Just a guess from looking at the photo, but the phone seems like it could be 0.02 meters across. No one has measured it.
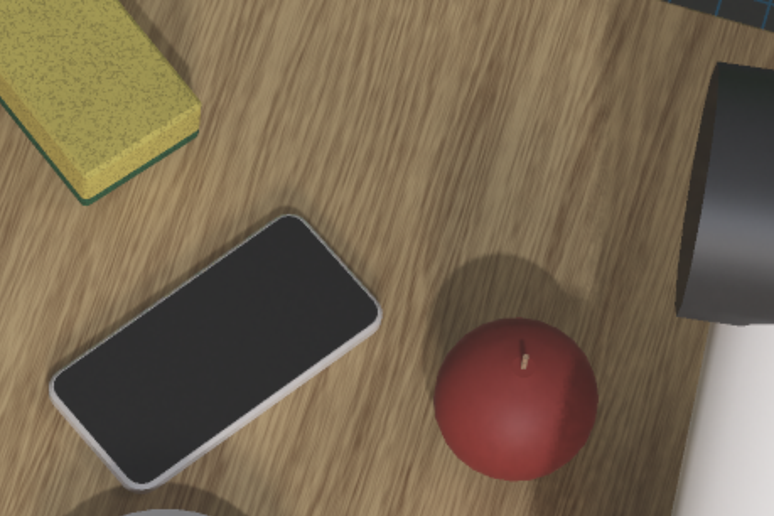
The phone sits 2.37 meters from the camera.
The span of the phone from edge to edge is 0.07 meters.
